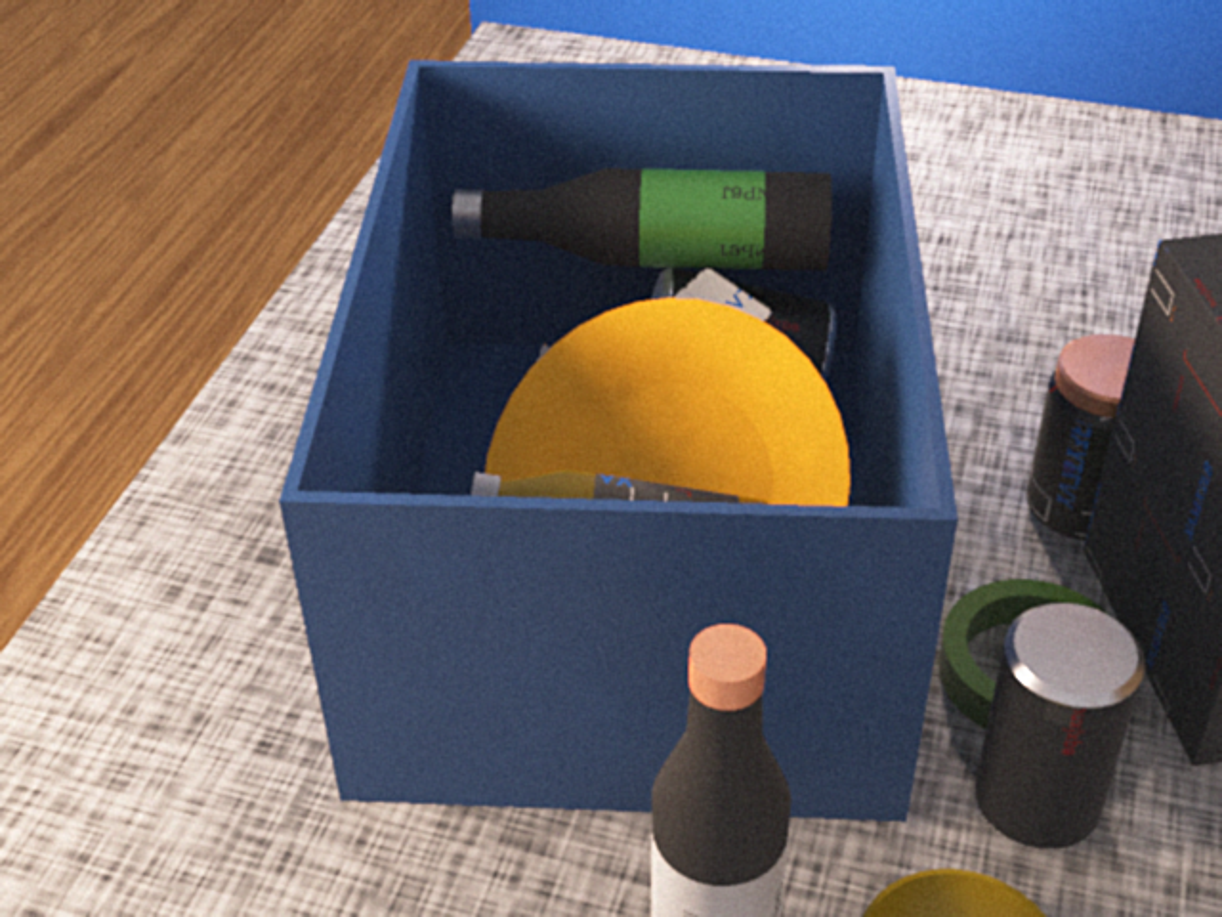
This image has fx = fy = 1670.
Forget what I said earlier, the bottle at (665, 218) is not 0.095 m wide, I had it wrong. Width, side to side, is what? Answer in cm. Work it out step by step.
Distance ≈ 102.3 cm
Edge pixels: (641, 266), (643, 169)
Size in pixels = √((643 - 641)² + (266 - 169)²) = 97 px
Physical size = distance · size in pixels / focal length = 102.3 · 97 / 1670 = 5.9 cm
